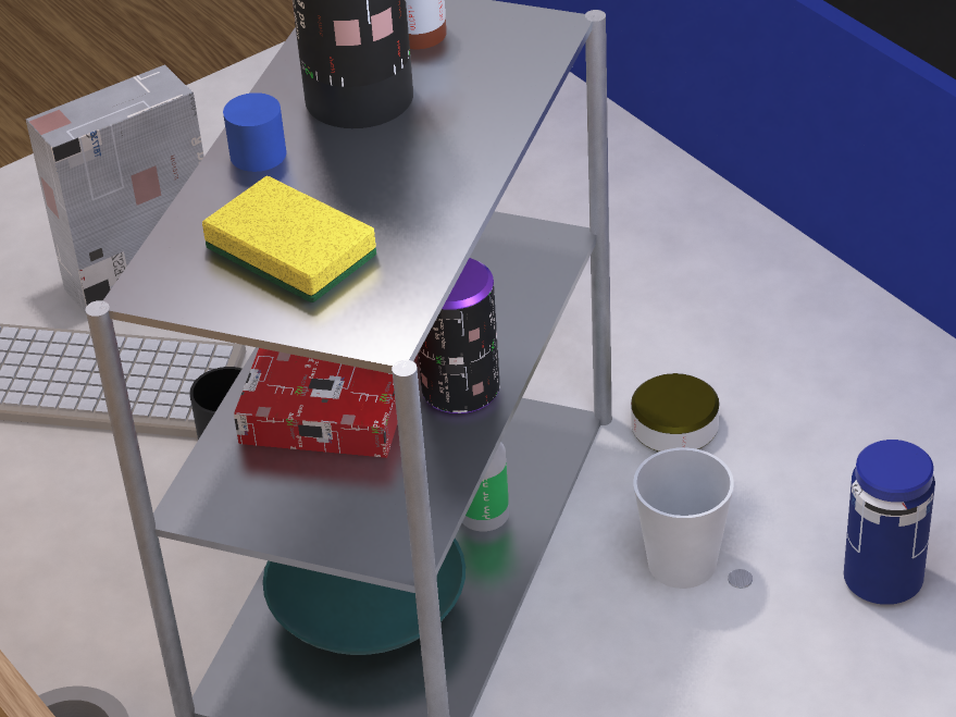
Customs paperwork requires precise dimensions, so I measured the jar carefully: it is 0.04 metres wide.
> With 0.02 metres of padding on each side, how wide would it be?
0.08 metres
